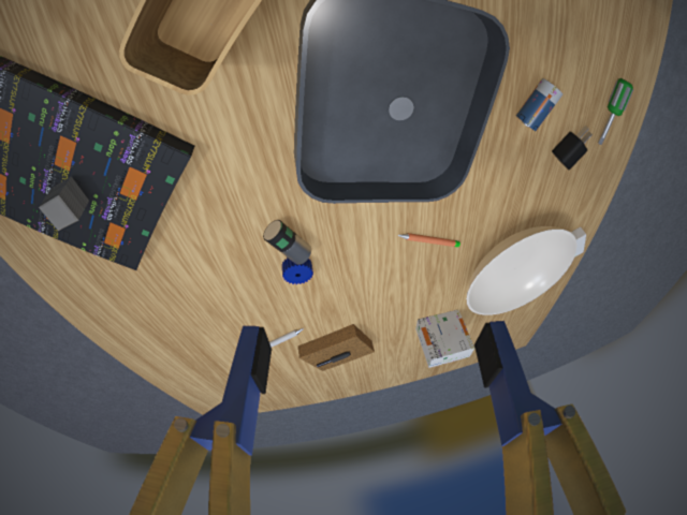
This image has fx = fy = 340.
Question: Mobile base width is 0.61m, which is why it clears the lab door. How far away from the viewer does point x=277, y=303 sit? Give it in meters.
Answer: 0.452m

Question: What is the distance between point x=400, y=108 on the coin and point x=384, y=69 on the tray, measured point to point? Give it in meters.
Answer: 0.04m

